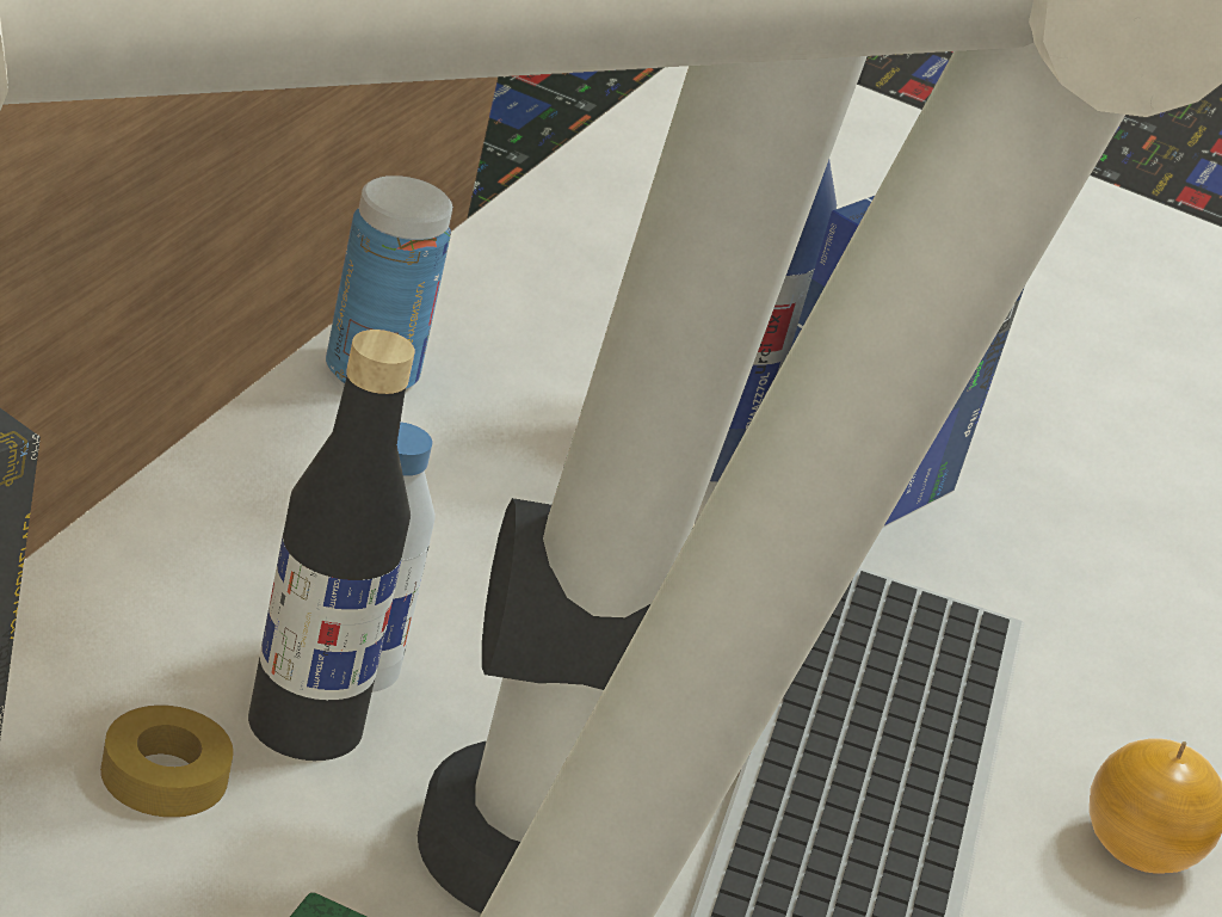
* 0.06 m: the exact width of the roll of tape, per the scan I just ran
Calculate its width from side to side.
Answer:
0.06 m.
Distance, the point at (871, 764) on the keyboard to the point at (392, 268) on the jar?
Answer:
Approximately 0.42 m.
